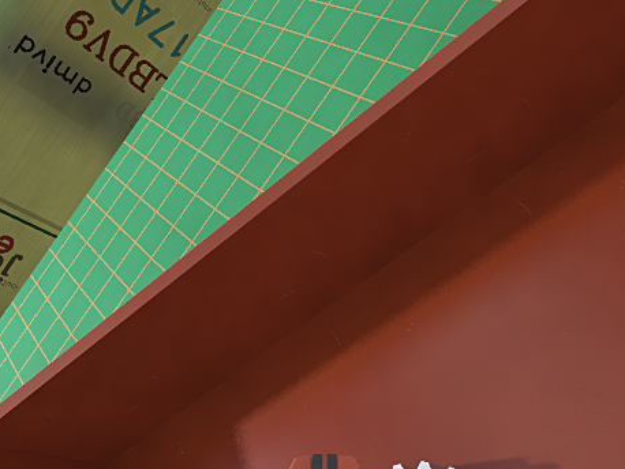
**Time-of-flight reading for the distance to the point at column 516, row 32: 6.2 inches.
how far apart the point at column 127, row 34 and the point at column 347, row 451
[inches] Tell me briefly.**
17.4 inches

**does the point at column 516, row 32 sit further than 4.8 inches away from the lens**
yes

